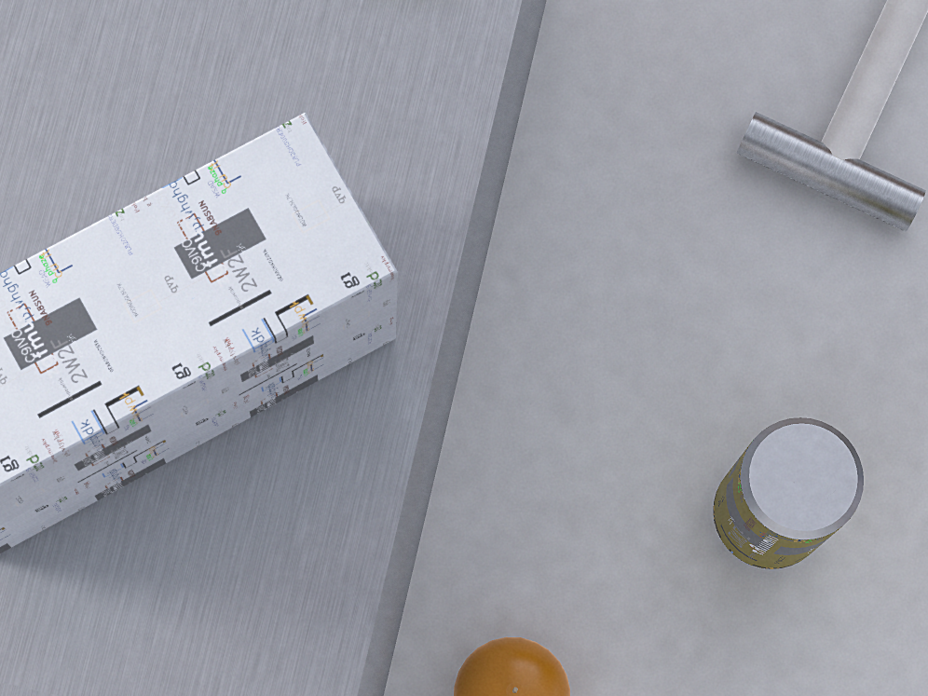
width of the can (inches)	2.5
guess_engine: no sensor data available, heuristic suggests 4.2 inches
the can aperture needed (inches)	2.5
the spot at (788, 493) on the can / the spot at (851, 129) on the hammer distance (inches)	10.2
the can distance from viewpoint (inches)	53.2
